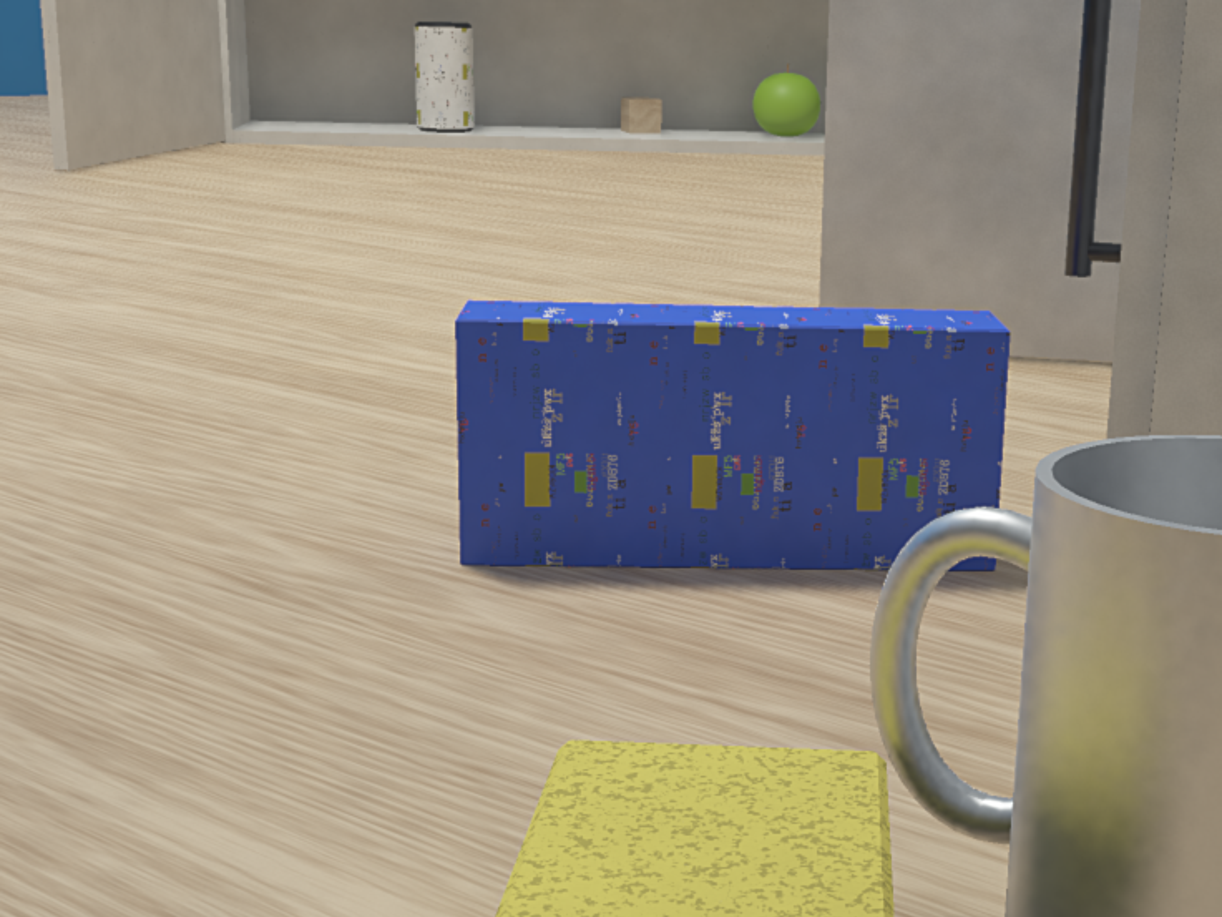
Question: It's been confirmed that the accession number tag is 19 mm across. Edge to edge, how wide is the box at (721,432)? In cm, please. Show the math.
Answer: Depth ≈ 66.1 cm
Edge pixels: (730, 567), (733, 306)
Size in pixels = √((733 - 730)² + (567 - 306)²) = 261 px
Focal length ≈ 1970 px
Physical size = depth × size in pixels / focal length = 66.1 × 261 / 1970 = 8.8 cm
